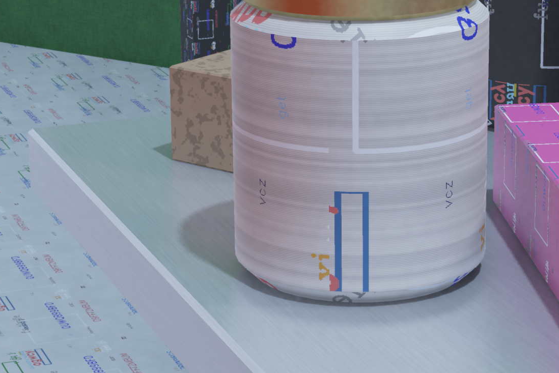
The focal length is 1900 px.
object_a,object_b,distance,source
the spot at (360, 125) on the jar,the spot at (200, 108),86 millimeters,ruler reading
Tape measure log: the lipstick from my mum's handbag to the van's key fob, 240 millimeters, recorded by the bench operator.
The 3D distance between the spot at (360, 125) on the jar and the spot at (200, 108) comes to 86 millimeters.
